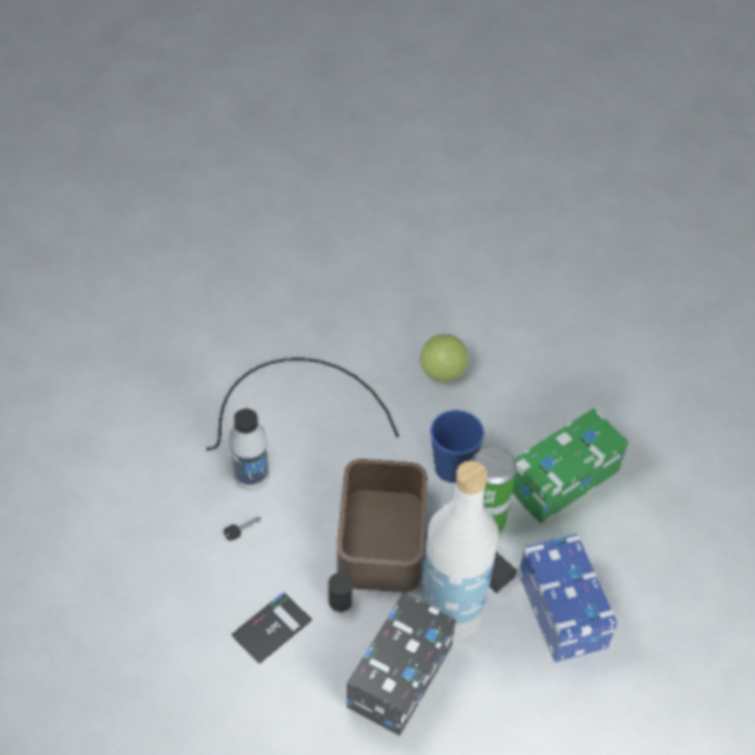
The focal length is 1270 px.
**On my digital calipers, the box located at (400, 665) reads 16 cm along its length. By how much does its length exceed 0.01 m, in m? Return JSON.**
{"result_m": 0.15}

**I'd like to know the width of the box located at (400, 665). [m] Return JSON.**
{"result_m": 0.09}

